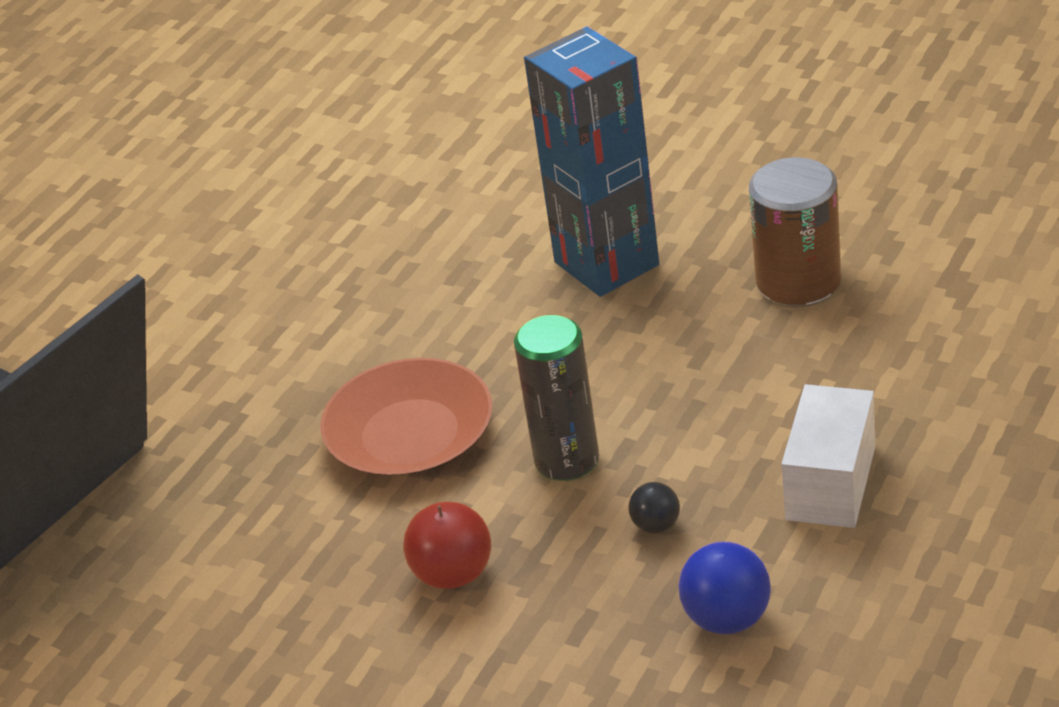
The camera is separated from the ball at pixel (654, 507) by 1.62 meters.
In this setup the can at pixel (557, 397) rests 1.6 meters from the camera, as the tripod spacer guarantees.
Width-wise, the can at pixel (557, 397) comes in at 0.05 meters.
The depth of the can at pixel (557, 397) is 1.6 meters.
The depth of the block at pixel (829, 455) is 1.56 meters.
